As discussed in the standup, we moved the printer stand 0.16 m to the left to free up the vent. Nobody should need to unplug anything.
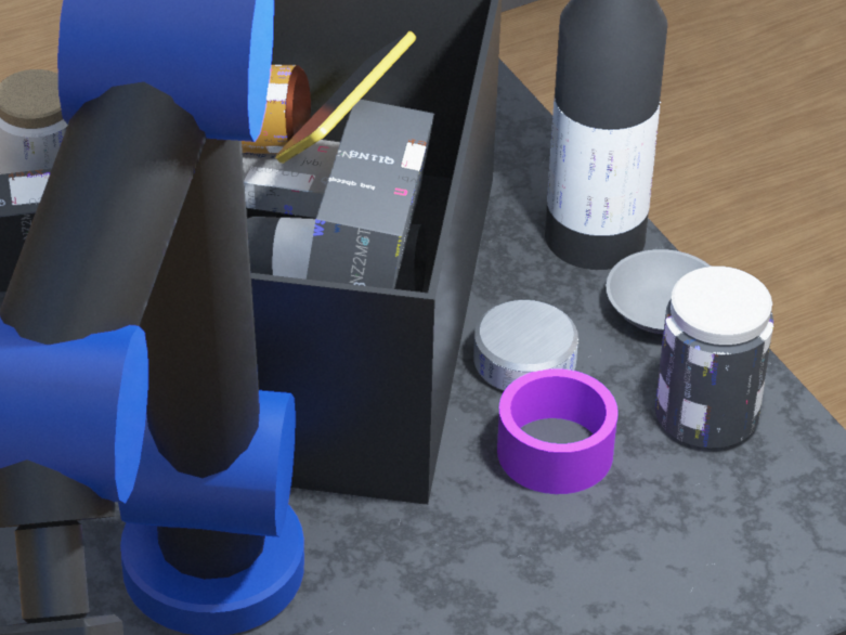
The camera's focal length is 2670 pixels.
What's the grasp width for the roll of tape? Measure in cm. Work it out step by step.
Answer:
Depth ≈ 209.5 cm
Opposite edges: (498, 427), (614, 435)
Size in pixels = √((614 − 498)² + (435 − 427)²) = 116 px
True size = depth × size in pixels ÷ focal length = 209.5 × 116 ÷ 2670 = 9.1 cm
